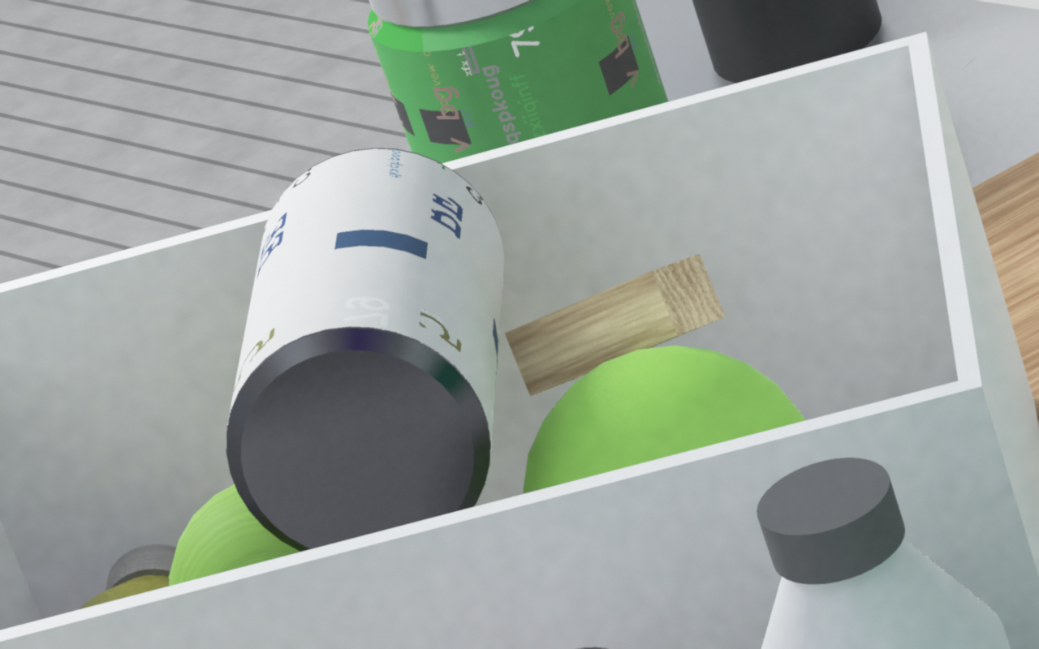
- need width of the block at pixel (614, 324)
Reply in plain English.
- The physical width of the block at pixel (614, 324) comes out to 0.017 m.
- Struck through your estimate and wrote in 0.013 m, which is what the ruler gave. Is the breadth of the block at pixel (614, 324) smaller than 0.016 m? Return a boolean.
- true
